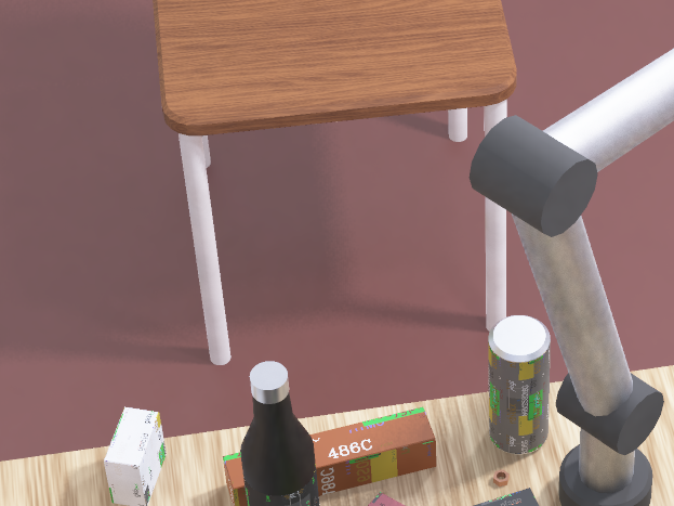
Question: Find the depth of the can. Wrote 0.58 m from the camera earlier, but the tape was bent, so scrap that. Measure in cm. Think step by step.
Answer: Real span ≈ 5.1 cm
Edge pixels: (489, 384), (549, 384)
Apparent span = 549 - 489 = 60 px
Focal length ≈ 2410 px
Distance from the camera = focal length * real span / apparent span = 2410 * 5.1 / 60 = 204.8 cm
